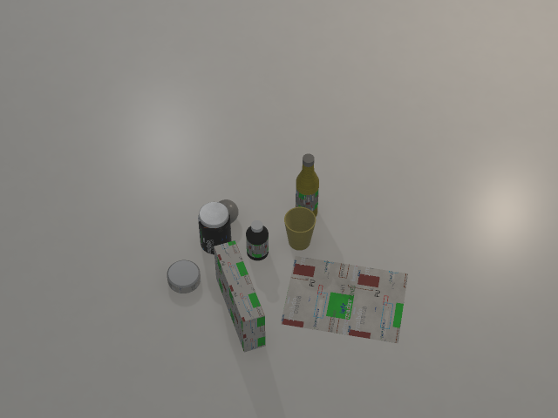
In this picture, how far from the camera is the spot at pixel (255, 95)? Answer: Relative to the camera, the spot at pixel (255, 95) sits at a depth of 11 feet.
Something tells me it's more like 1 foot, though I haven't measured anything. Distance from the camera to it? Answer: In camera coordinates, the spot at pixel (255, 95) has a depth of 11 feet.
